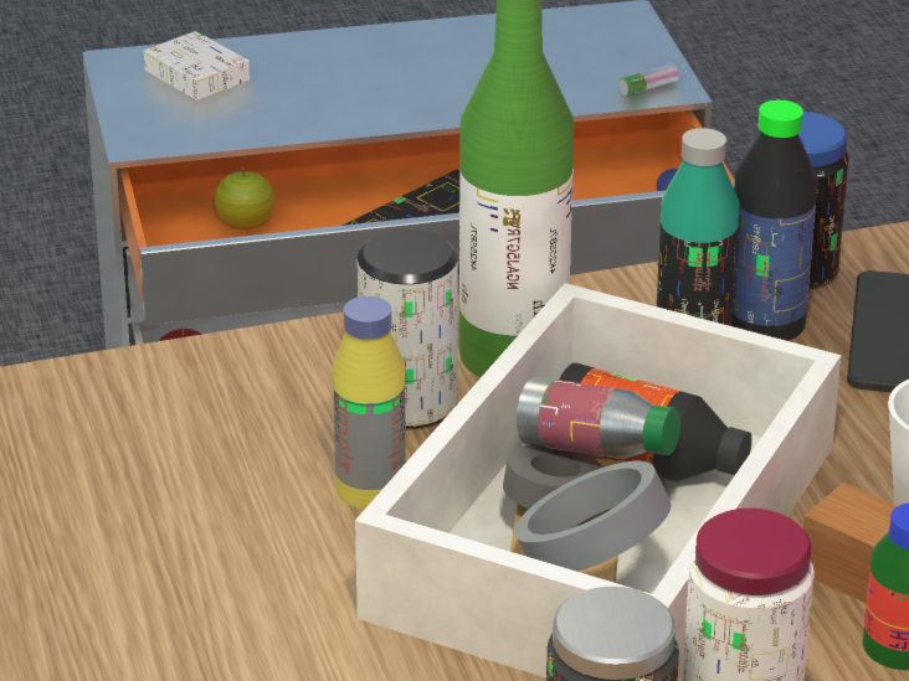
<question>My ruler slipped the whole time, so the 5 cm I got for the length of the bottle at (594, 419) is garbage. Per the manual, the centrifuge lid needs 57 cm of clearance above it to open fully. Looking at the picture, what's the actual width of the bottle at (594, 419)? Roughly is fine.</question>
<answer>4 cm</answer>
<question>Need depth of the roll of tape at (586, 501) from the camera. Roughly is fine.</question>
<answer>171 cm</answer>
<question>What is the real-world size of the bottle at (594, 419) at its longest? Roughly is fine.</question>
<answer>10 cm</answer>
